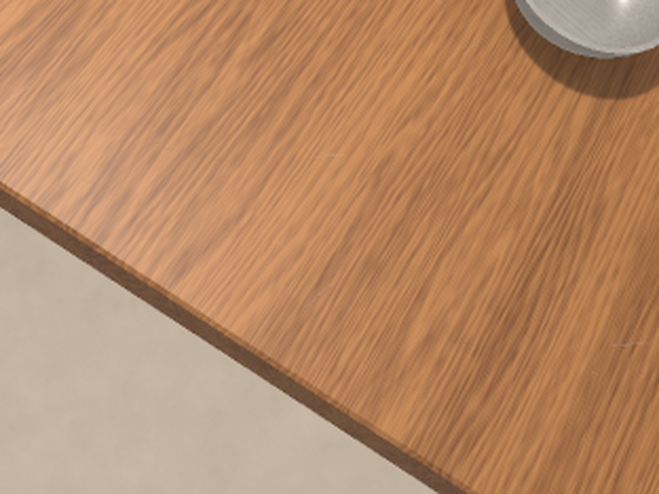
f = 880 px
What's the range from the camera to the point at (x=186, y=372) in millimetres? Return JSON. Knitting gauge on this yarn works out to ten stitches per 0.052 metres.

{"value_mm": 1106}

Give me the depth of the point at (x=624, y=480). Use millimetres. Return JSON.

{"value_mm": 380}

